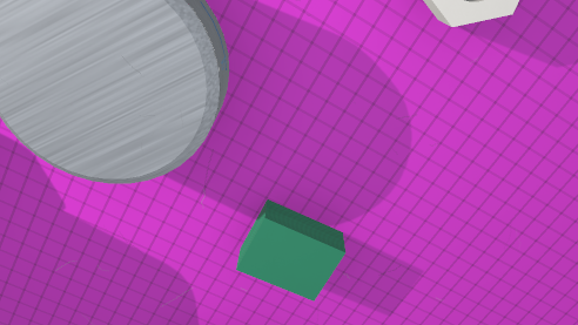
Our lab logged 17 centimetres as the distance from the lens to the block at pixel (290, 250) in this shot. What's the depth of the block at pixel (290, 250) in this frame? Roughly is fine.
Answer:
17 centimetres
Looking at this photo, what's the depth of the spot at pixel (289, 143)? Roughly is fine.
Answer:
17 centimetres
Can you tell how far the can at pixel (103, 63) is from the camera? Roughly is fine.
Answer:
13 centimetres
